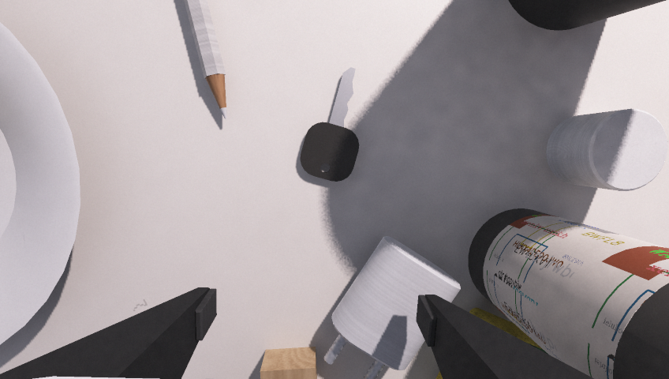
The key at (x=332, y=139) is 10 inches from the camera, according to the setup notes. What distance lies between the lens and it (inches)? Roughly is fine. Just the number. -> 10
